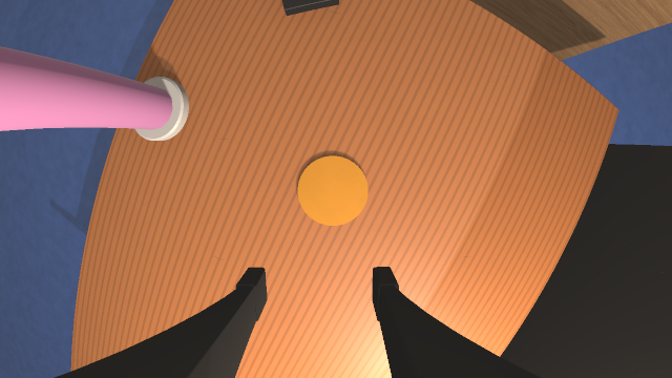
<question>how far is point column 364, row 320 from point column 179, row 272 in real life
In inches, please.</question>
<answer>11.1 inches</answer>
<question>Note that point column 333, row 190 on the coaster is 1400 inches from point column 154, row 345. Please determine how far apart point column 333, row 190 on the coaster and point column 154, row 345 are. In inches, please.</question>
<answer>1400 inches can't be right. It looks like about 14.7 inches.</answer>
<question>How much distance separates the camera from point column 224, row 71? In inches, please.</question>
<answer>16.7 inches</answer>
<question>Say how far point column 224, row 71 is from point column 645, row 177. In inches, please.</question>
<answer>29.1 inches</answer>
